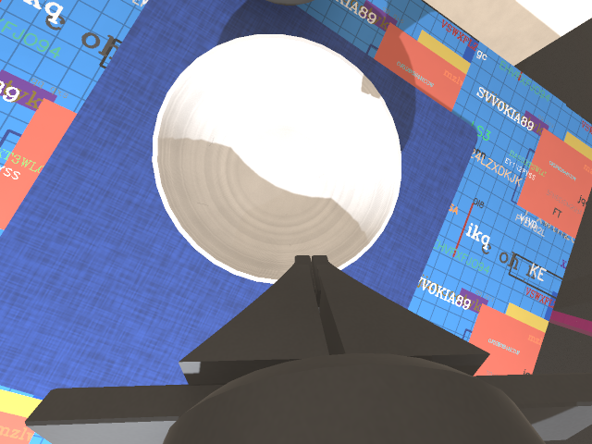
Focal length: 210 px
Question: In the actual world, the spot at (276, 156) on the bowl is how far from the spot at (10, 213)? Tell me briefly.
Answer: Looks like 20.5 cm.

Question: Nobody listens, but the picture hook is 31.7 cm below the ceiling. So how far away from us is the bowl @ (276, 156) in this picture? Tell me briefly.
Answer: 18.7 cm from the camera.

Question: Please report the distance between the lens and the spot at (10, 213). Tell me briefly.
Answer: Roughly 15.7 cm.

